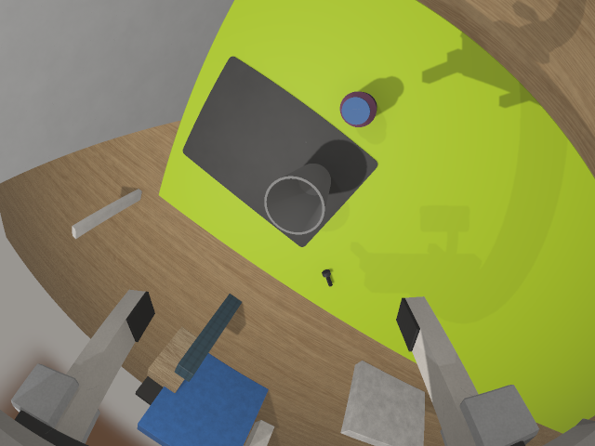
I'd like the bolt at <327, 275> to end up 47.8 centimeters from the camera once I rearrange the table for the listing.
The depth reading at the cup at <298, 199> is 41.9 centimeters.
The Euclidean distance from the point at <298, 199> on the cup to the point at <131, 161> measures 152.3 centimeters.
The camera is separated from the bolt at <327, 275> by 48.9 centimeters.
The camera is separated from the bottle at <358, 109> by 27.4 centimeters.
